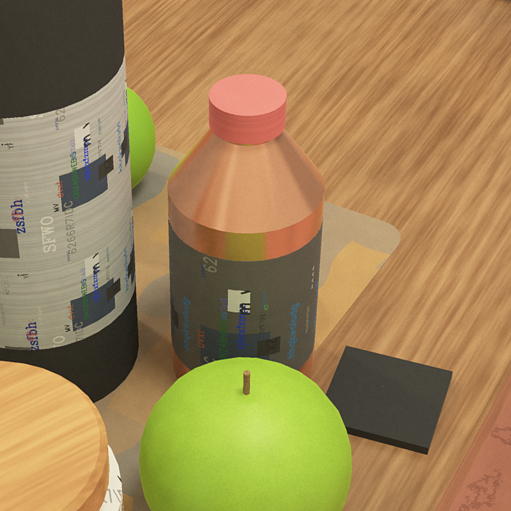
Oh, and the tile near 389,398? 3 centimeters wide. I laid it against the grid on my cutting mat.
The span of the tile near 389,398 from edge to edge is 3 centimeters.
